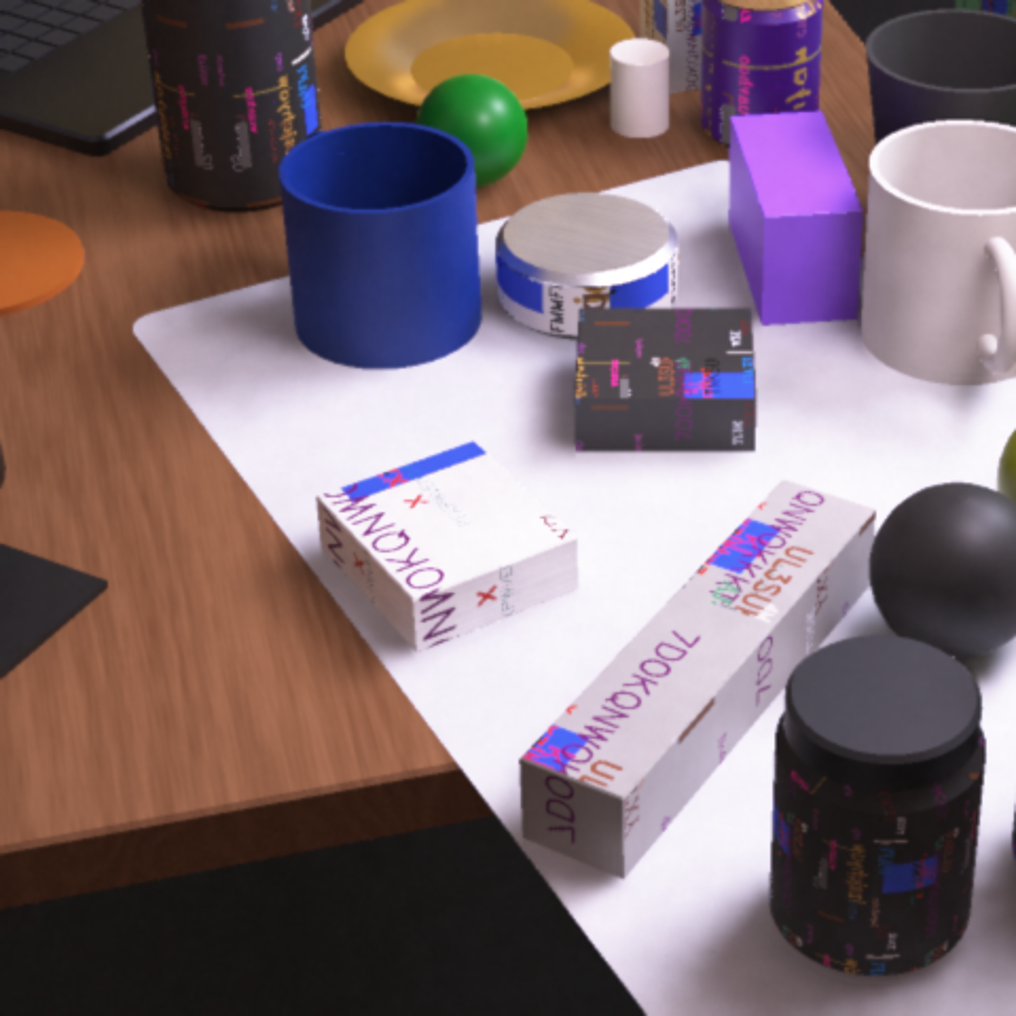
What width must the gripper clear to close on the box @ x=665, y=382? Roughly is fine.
8 cm

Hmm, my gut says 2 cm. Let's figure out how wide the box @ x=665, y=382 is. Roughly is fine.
8 cm

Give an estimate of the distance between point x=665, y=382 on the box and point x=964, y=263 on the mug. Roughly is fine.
14 cm

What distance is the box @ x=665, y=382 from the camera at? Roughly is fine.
103 cm

